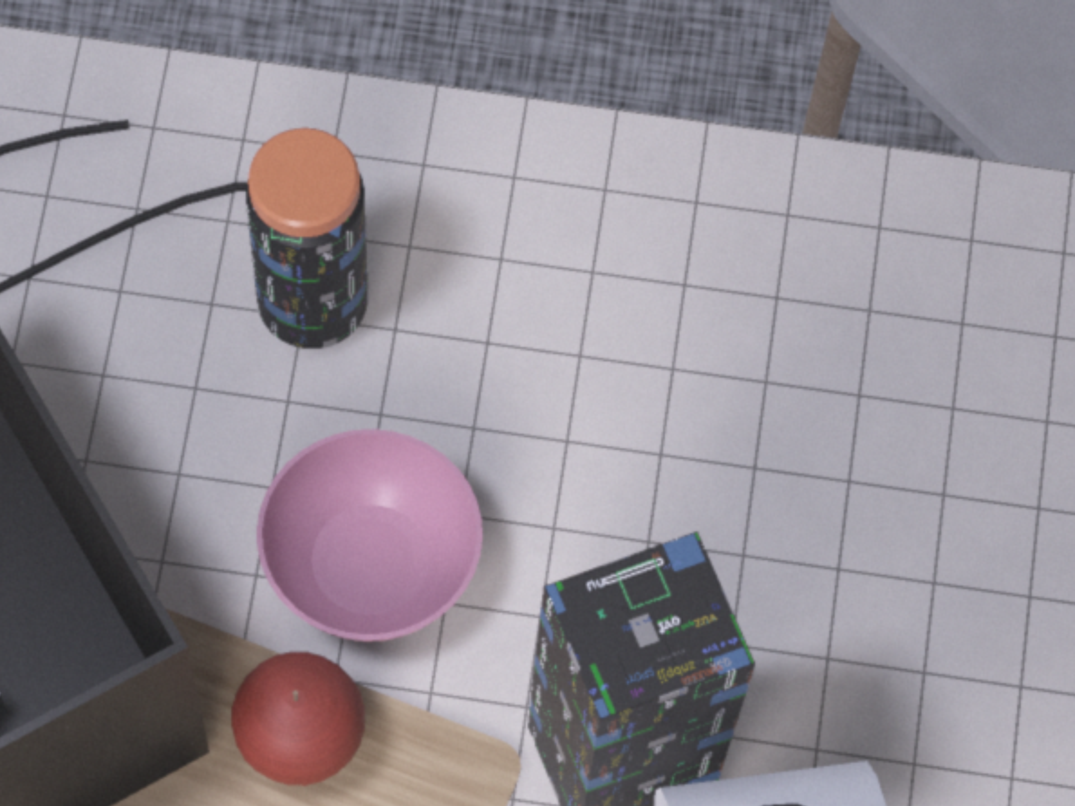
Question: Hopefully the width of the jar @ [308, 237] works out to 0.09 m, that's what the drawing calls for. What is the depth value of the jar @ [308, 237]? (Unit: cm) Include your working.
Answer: Real size ≈ 6.0 cm
Endpoints: (249, 240), (365, 236)
Size in the image = sqrt((365 - 249)^2 + (240 - 236)^2) = 116 px
Focal length ≈ 3130 px
Distance = focal length * real size / size in the image = 3130 * 6.0 / 116 = 161.9 cm
